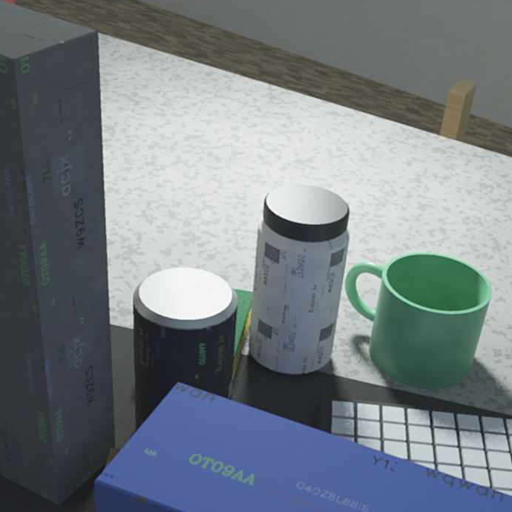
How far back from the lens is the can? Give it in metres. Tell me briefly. Looks like 0.536 m.
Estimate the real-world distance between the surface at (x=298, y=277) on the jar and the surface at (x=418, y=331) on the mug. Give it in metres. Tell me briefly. approx 0.106 m
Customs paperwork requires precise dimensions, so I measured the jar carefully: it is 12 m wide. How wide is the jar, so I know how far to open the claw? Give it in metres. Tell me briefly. About 0.066 m, going by the photo. Is 12 m a typo?
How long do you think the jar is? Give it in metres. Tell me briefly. Looks like 0.146 m.
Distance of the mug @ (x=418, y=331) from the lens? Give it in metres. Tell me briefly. 0.674 m.
